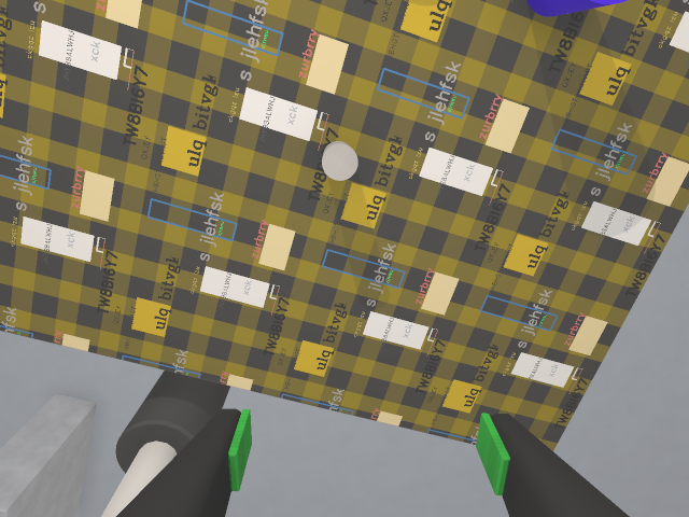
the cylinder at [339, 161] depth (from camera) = 32.9 centimetres.
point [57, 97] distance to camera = 36.2 centimetres.
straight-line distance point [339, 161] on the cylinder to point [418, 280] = 15.6 centimetres.
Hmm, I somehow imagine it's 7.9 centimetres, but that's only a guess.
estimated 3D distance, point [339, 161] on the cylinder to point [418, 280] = 15.6 centimetres.
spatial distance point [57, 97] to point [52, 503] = 117.6 centimetres.
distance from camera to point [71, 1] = 34.2 centimetres.
